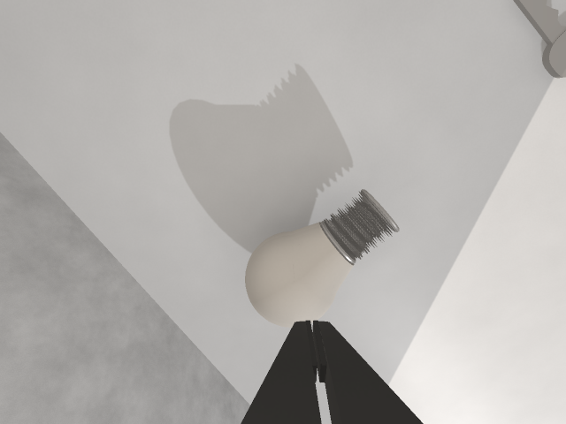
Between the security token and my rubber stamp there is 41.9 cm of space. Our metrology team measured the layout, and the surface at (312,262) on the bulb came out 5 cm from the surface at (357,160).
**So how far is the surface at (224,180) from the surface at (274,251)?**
4.1 cm

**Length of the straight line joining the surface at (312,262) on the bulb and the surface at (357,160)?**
5 cm

